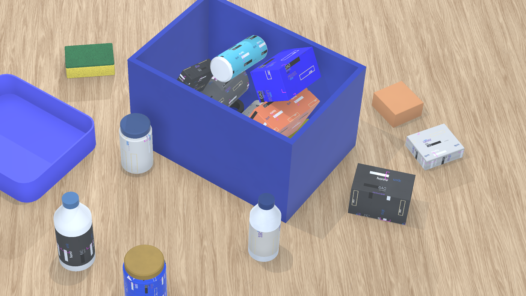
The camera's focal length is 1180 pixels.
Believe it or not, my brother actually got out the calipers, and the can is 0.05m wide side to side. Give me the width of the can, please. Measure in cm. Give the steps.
Physical size = 5.0 cm (your figure)
No estimate is needed, so the answer is 5.0 cm.
